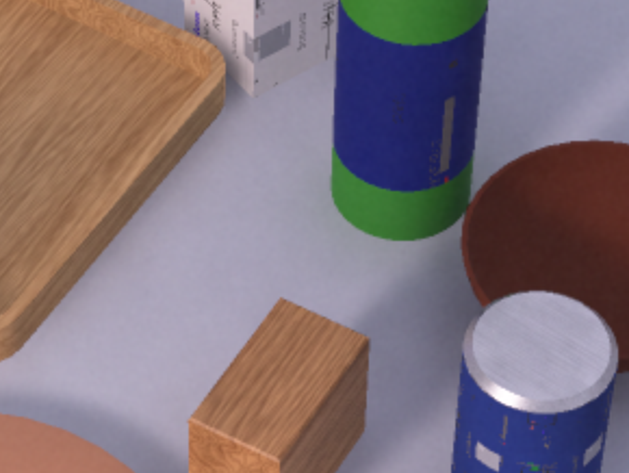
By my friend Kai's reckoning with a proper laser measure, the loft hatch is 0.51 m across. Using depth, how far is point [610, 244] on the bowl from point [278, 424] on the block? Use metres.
~0.26 m

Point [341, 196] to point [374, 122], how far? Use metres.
~0.08 m

